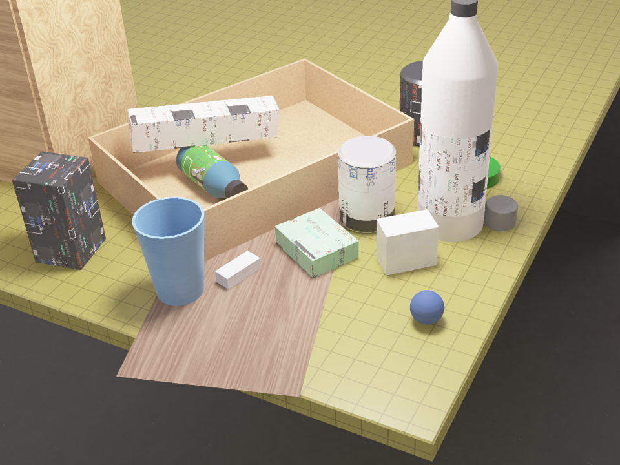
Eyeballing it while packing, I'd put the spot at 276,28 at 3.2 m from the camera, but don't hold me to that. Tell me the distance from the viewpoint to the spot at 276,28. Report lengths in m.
1.711 m

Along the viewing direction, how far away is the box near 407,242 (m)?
1.079 m

